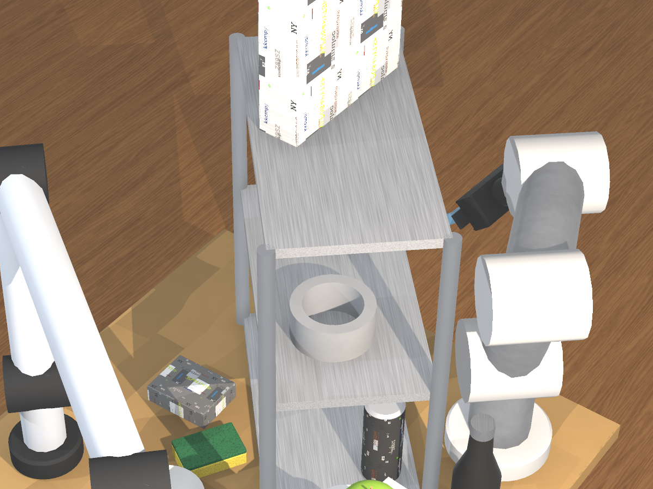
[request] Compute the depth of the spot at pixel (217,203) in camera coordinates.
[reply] 358 centimeters
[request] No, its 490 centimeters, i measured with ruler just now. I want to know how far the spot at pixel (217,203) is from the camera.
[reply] 490 centimeters
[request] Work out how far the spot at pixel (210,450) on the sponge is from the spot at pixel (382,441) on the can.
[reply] 33 centimeters
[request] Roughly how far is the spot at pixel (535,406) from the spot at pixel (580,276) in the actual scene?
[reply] 50 centimeters
